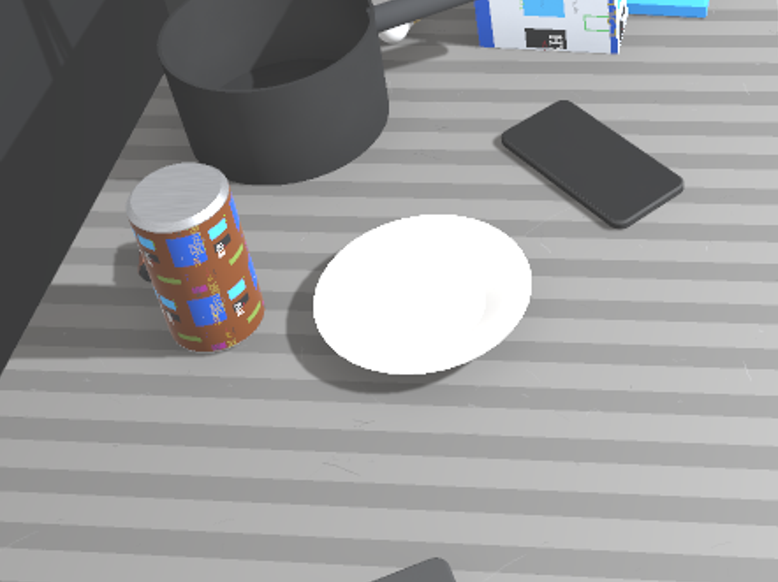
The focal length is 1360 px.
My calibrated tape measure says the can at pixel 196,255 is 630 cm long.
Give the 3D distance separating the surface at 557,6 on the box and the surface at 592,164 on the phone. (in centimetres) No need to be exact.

17 cm

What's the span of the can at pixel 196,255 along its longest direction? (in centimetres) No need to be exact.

630 cm can't be right. It looks like about 13 cm.

